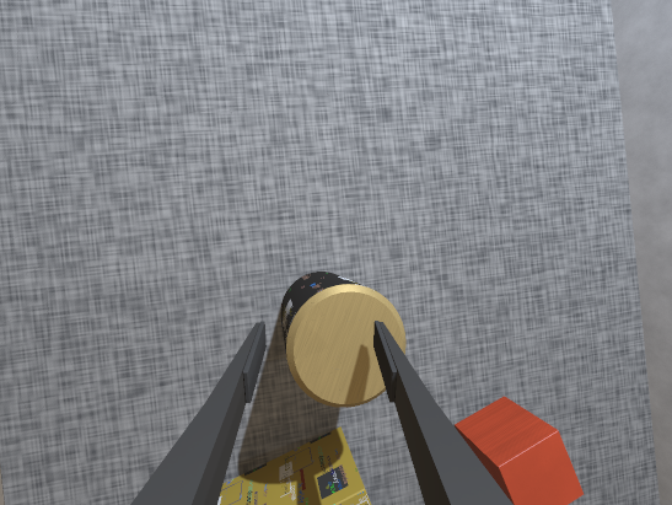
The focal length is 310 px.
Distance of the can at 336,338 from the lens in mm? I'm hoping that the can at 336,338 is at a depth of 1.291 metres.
182
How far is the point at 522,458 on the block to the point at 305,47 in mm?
405
